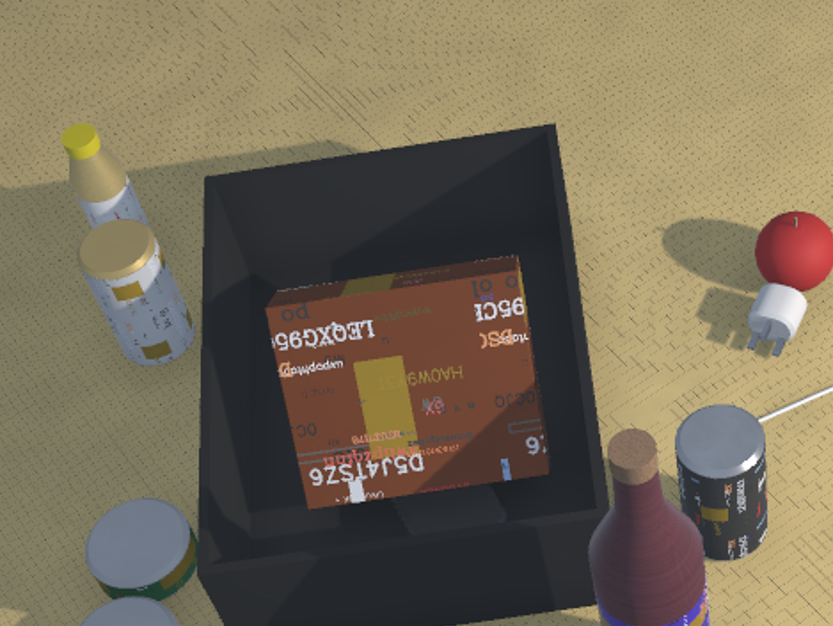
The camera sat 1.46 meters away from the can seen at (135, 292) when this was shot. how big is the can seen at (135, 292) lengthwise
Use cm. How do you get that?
Depth ~ 146.0 cm, as given
Opposite edges: (103, 223), (171, 360)
Size in pixels = sqrt((171 - 103)**2 + (360 - 223)**2) = 153 px
Focal length ~ 1740 px
True size = depth * size in pixels / focal length = 146.0 * 153 / 1740 = 12.8 cm
